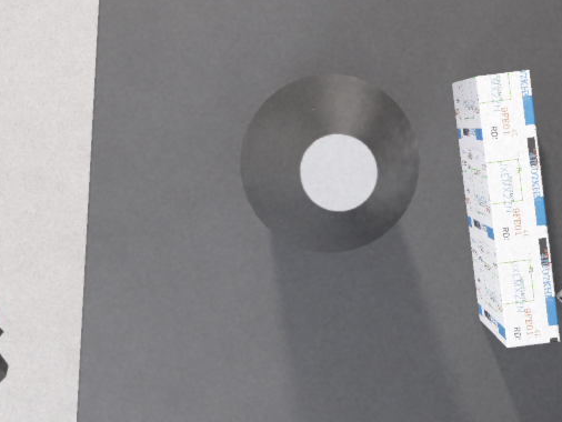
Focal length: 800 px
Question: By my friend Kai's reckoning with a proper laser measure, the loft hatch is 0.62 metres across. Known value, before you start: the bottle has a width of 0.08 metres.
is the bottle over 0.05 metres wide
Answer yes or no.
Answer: yes

